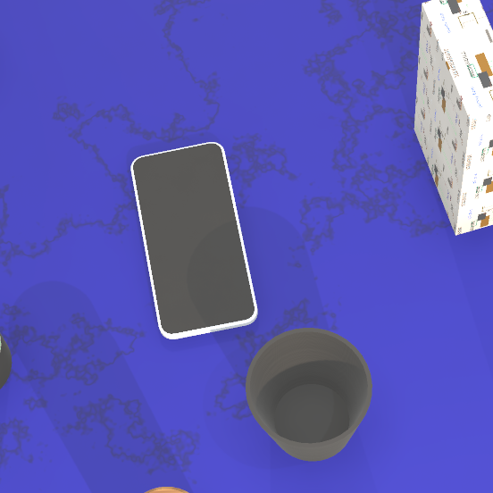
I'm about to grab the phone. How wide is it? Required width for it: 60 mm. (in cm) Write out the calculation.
Depth ≈ 121.0 cm
Edges: (146, 250), (240, 231)
Apparent size = √((240 - 146)² + (250 - 231)²) = 96 px
Focal length ≈ 1570 px
Real size = depth × apparent size / focal length = 121.0 × 96 / 1570 = 7.4 cm
